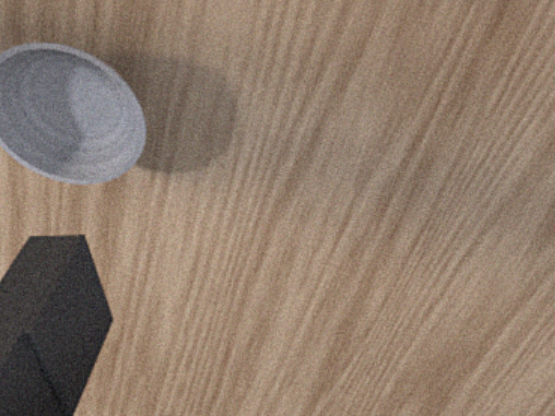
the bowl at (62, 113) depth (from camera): 357 mm
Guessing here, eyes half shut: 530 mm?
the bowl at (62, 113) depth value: 357 mm
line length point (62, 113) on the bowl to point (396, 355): 275 mm
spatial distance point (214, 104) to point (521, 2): 164 mm
